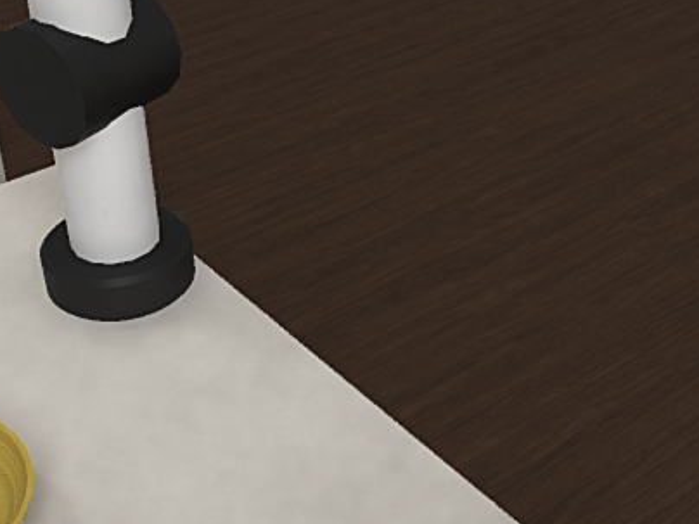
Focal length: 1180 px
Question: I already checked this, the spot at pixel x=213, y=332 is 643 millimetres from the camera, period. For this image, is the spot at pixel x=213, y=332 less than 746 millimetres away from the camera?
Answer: Yes.

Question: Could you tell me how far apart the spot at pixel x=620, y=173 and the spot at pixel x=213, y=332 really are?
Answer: The distance from the spot at pixel x=620, y=173 to the spot at pixel x=213, y=332 is 1687 millimetres.

